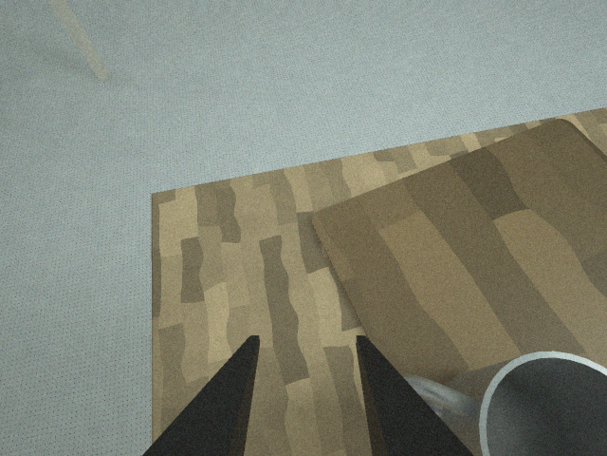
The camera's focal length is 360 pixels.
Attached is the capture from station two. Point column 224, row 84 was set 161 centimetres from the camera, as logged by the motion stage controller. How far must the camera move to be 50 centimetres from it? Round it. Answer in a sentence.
Going by the figure you gave, it's 111 centimetres.
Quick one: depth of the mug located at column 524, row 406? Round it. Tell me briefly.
23 centimetres.
